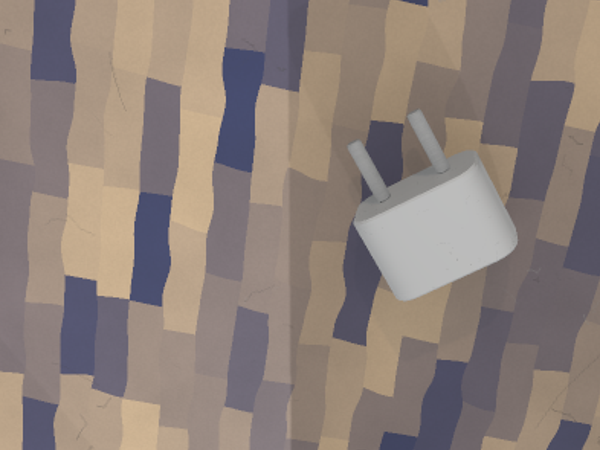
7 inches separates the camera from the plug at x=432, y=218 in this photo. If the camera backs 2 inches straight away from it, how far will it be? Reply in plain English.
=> Going by the figure you gave, it's 9 inches.
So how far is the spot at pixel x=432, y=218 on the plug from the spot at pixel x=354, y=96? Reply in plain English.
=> It comes to 1.3 inches.
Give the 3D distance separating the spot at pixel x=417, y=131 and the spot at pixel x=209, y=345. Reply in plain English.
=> It comes to 3.1 inches.
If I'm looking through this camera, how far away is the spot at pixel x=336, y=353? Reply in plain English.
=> Depth: 8.4 inches.
